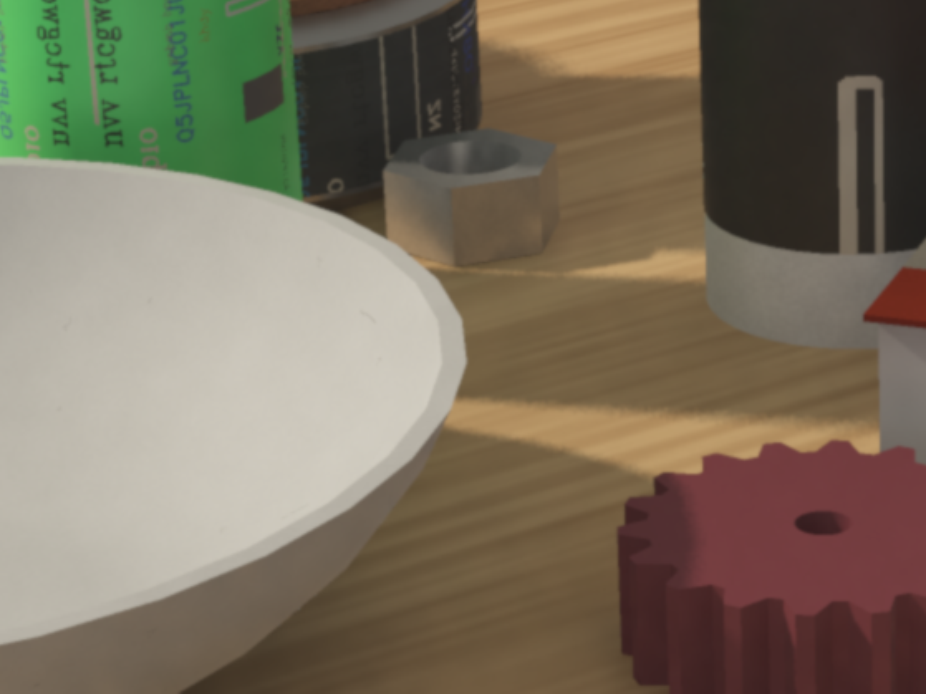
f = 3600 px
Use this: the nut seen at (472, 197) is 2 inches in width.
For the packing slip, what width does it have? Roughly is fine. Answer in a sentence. The span of the nut seen at (472, 197) from edge to edge is 2 inches.
